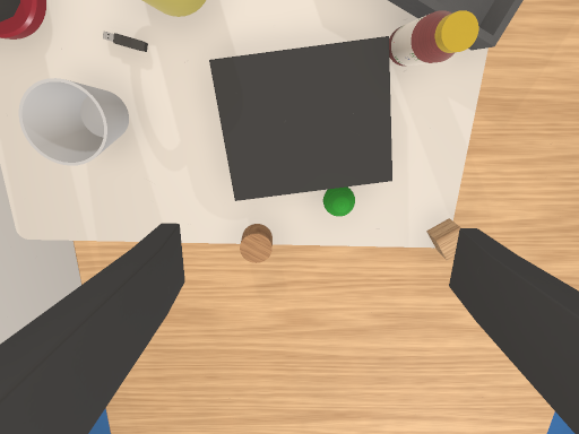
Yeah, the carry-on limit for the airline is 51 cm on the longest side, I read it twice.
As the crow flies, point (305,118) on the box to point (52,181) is 32.6 cm.
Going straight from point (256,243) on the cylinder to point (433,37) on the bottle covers 28.9 cm.
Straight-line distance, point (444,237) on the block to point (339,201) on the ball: 14.6 cm.
